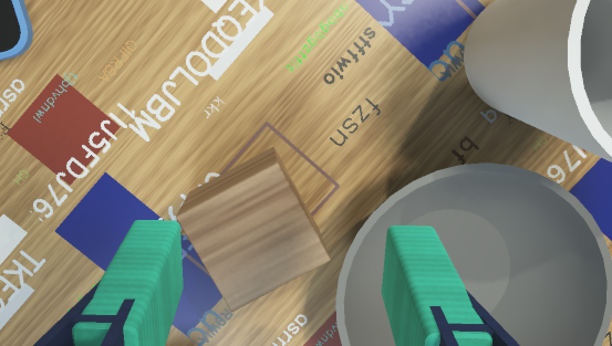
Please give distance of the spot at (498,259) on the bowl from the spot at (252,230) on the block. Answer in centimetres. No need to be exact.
11 centimeters
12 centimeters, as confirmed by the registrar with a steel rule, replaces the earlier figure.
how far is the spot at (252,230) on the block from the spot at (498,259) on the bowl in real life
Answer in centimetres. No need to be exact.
12 centimeters
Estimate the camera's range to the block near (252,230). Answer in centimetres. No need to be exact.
20 centimeters
